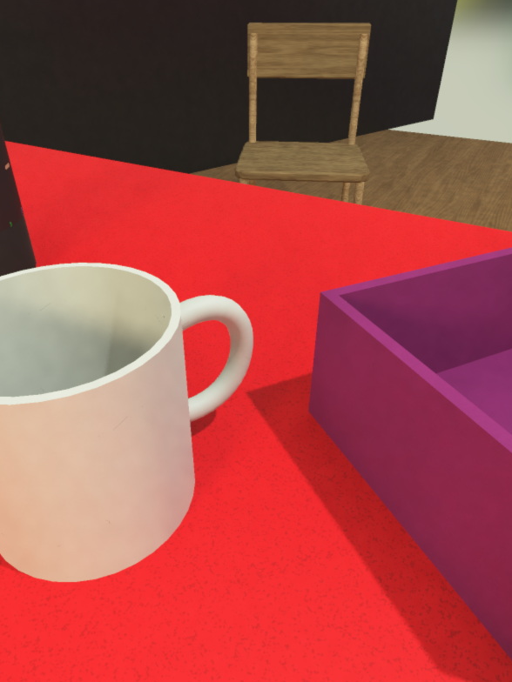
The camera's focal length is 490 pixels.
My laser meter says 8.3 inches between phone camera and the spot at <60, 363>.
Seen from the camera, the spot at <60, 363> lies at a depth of 8.3 inches.
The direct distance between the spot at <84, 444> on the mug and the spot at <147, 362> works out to 1.1 inches.
